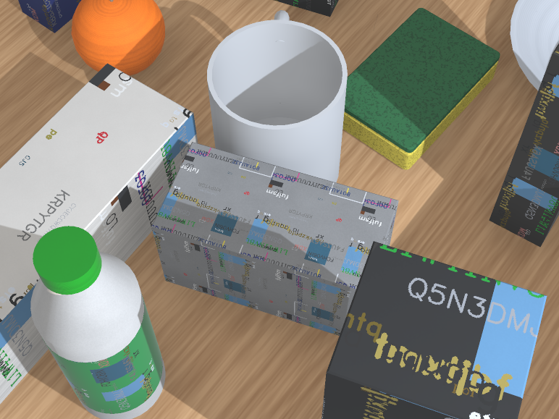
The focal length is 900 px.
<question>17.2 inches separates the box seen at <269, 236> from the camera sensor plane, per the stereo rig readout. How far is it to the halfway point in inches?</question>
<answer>8.6 inches</answer>
